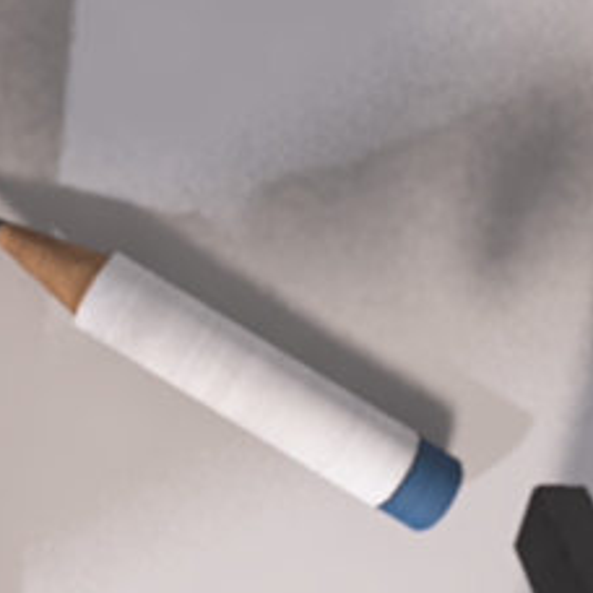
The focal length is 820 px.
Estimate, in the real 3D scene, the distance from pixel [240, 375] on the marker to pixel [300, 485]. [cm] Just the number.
3.5

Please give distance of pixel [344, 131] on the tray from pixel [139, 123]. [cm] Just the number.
4.1

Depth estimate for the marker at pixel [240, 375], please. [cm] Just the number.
15.7

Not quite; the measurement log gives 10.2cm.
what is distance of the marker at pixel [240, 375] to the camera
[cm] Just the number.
10.2

